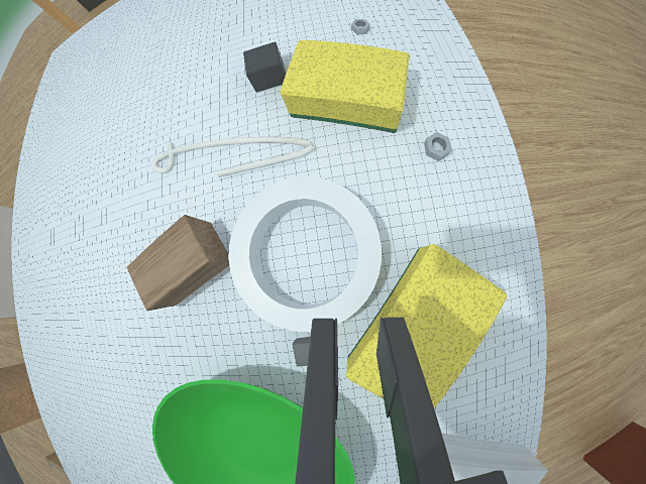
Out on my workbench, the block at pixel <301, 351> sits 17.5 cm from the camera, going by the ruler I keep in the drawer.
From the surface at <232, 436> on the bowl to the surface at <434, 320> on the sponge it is 18.2 cm.
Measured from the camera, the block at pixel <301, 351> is 17.5 cm away.
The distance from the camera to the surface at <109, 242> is 21.8 cm.
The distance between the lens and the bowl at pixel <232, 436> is 18.7 cm.
